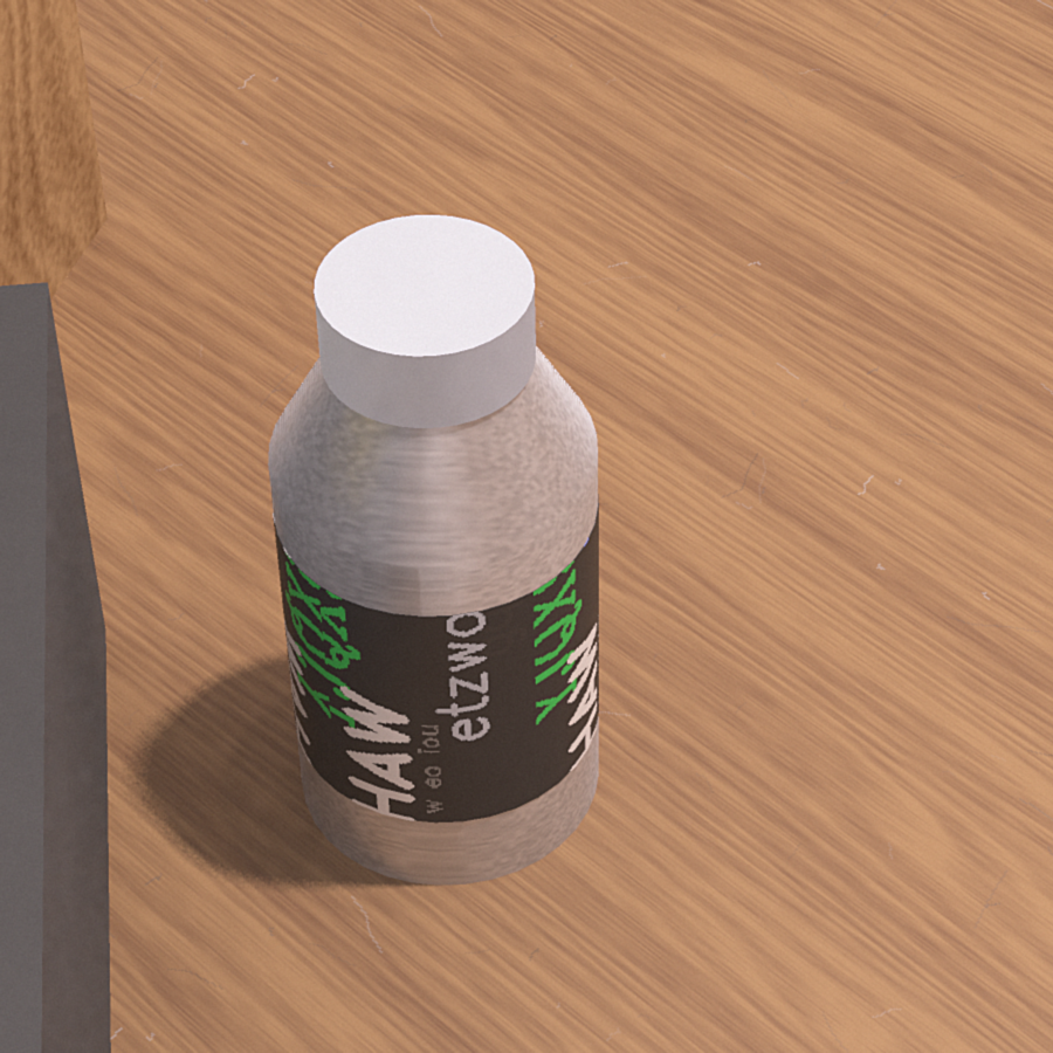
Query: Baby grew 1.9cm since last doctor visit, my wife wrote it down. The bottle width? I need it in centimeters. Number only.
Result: 4.6
